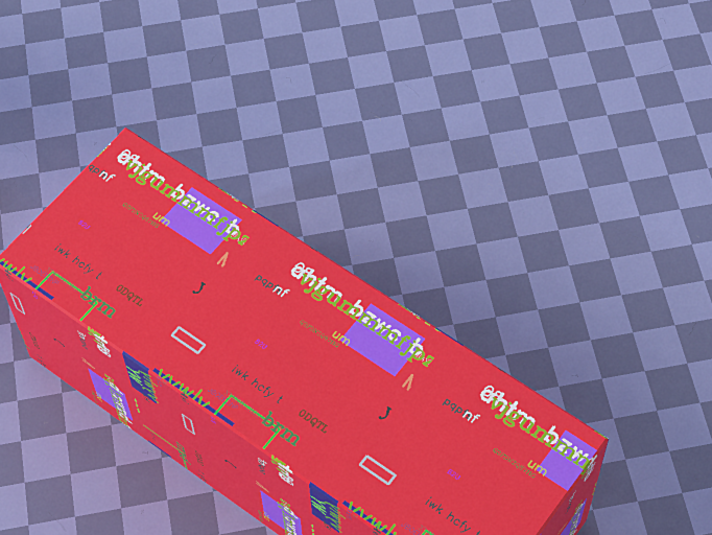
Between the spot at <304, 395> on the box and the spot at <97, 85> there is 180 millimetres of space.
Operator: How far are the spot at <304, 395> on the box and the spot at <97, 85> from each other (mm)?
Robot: 180 millimetres
